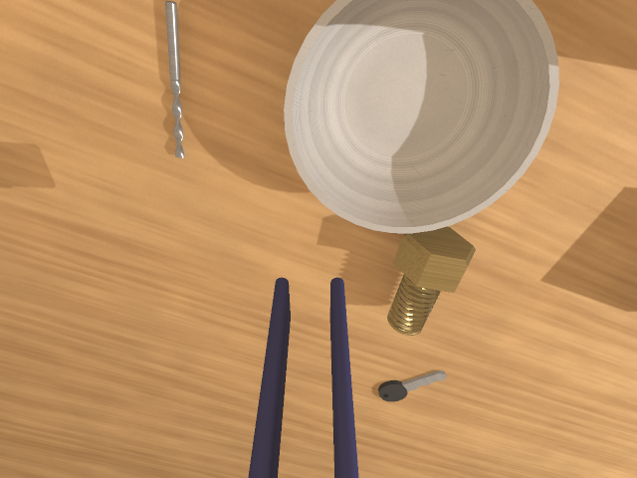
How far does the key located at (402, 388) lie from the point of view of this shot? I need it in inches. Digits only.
10.5
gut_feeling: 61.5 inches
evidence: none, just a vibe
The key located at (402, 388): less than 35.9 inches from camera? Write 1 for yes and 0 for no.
1
